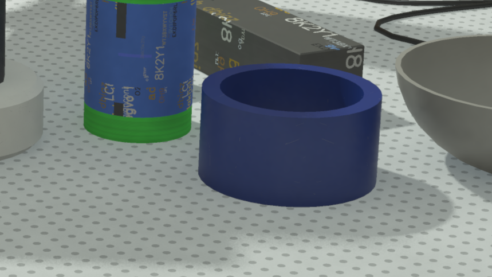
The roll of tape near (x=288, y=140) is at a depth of 985mm.
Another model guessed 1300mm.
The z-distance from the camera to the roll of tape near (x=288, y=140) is 985mm.
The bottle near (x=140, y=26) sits 1064mm from the camera.
